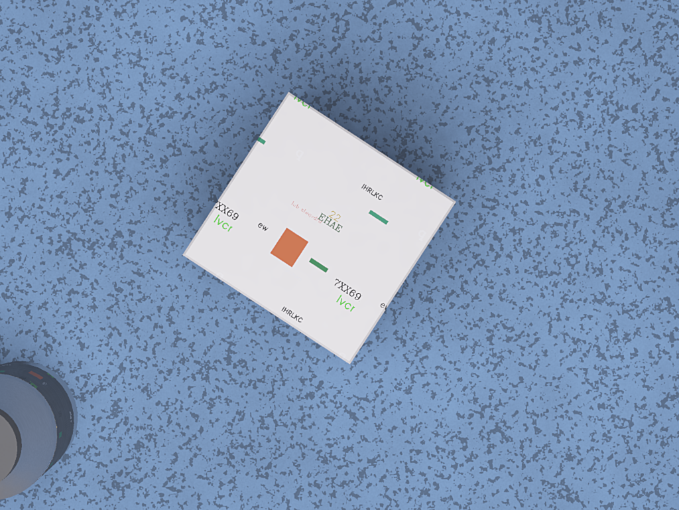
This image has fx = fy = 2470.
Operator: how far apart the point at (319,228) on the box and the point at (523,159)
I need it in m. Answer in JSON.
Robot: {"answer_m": 0.15}
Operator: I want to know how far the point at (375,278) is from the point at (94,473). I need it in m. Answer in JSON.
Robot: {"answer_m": 0.187}
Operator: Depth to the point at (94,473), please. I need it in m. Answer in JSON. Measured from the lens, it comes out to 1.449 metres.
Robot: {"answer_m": 1.449}
